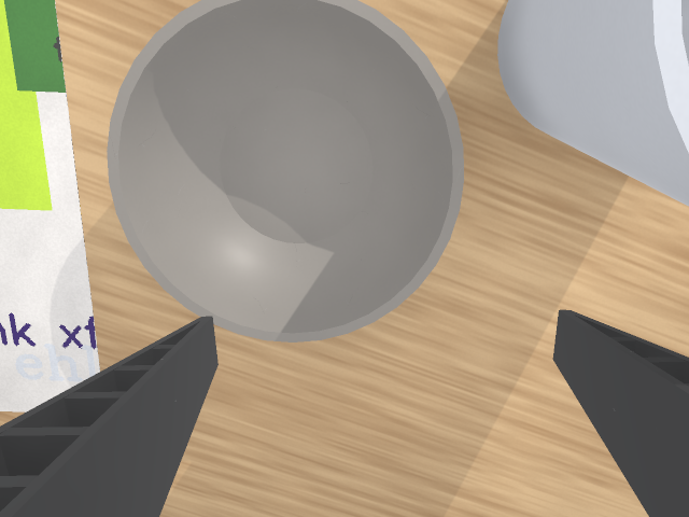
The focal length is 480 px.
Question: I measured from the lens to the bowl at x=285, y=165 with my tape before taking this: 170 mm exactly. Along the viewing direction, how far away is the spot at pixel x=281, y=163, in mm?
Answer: 170 mm

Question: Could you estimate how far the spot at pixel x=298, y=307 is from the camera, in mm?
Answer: 166 mm

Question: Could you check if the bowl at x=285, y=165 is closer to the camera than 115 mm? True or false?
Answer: False

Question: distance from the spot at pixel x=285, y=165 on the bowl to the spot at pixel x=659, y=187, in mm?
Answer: 114 mm

